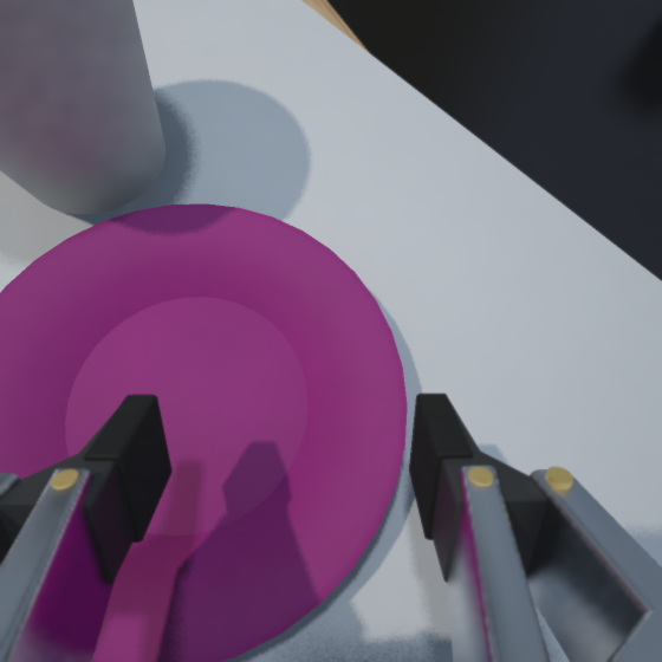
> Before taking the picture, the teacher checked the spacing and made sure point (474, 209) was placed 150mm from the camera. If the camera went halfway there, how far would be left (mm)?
75mm.
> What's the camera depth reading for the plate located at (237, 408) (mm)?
121mm.
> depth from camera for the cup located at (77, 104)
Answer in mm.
104mm.
